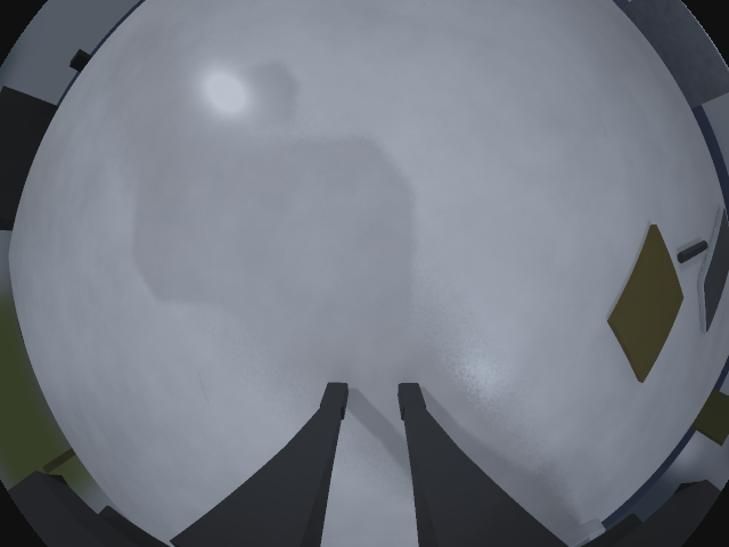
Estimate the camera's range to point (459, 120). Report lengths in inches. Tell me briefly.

Measured from the camera, point (459, 120) is 4 inches away.

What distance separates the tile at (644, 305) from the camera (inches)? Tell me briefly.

The tile at (644, 305) is at a depth of 3.7 inches.

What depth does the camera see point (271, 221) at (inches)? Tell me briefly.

Along the camera's viewing axis, point (271, 221) is 4.3 inches out.

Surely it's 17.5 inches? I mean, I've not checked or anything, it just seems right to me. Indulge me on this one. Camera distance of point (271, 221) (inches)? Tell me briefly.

Point (271, 221) sits 4.3 inches from the camera.

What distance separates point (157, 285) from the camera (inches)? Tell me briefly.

The scene depth at point (157, 285) is 4.6 inches.

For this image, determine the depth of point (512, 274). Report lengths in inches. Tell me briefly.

The camera sees point (512, 274) at a depth of 4.1 inches.

